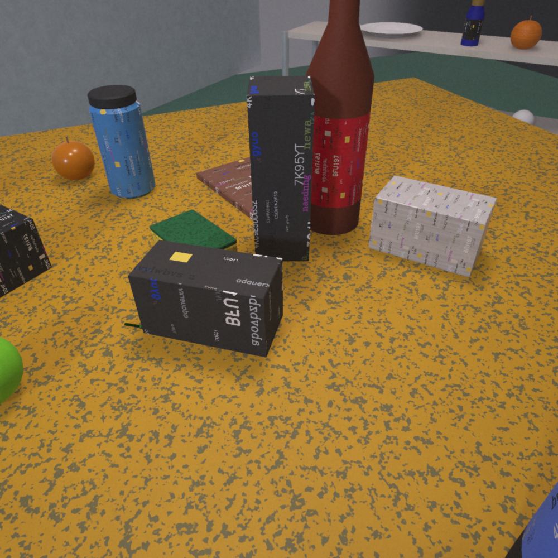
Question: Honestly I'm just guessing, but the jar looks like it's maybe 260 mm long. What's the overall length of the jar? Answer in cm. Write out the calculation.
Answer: Depth: about 64.1 cm
Opposite edges: (110, 85), (132, 198)
Span in pixels = sqrt((132 - 110)^2 + (198 - 85)^2) = 115 px
Focal length: about 460 px
Actual span = depth * span in pixels / focal length = 64.1 * 115 / 460 = 16.0 cm
